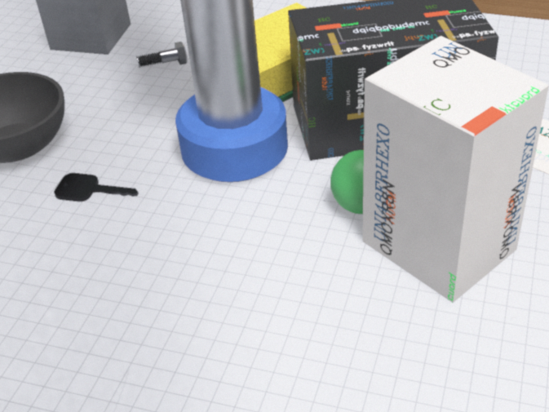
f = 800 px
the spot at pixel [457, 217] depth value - 40.2 centimeters
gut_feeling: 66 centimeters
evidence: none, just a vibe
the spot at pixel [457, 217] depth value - 40.2 centimeters
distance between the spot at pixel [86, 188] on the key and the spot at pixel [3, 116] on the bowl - 10.8 centimeters
